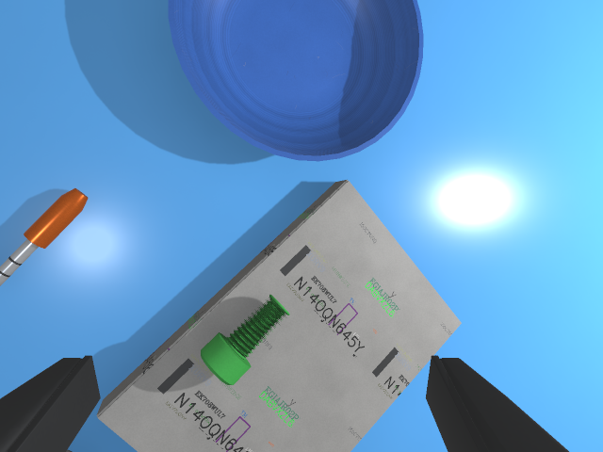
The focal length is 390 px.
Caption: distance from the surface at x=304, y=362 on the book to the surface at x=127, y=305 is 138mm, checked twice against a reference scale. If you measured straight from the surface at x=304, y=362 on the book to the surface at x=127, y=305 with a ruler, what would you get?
138mm

